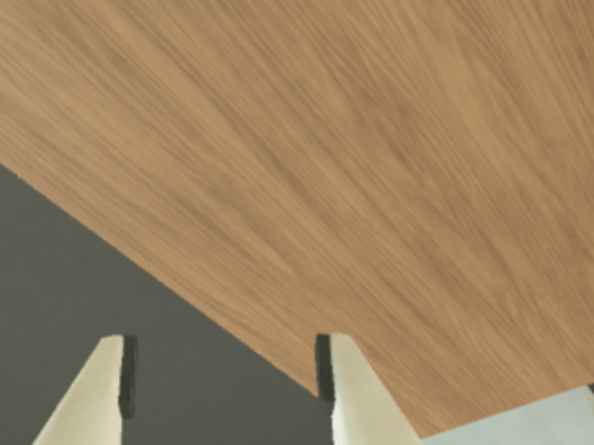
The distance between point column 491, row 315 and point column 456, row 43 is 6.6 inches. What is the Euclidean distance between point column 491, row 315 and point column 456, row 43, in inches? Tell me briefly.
The distance from point column 491, row 315 to point column 456, row 43 is 6.6 inches.
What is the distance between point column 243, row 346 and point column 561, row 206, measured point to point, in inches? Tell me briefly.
Between point column 243, row 346 and point column 561, row 206, the distance is 48.3 inches.
